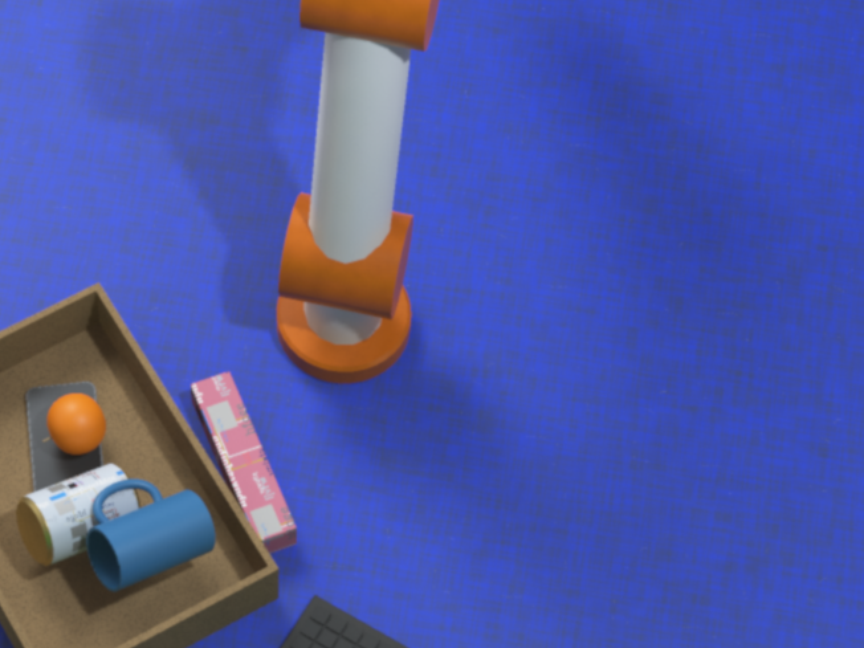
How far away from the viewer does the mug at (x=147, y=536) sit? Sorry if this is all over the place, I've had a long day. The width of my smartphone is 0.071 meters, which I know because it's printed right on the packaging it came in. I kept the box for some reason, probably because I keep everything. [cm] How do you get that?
True size ≈ 12.5 cm
Opposite edges: (87, 548), (201, 501)
Size in the image = √((201 − 87)² + (548 − 501)²) = 123 px
Focal length ≈ 2890 px
Depth = focal length × true size / size in the image = 2890 × 12.5 / 123 = 293.7 cm
